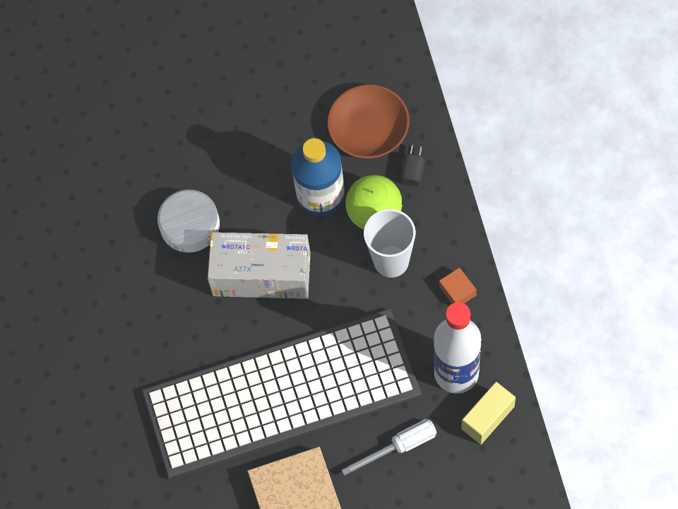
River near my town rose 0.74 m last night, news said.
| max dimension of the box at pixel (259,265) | 0.14 m |
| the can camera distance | 2.57 m |
